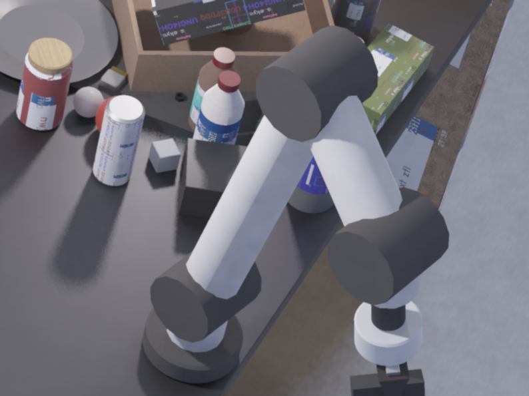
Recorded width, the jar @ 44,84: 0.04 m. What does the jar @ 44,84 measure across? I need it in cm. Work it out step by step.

True size ≈ 4.0 cm (as stated)
Answer: 4.0 cm
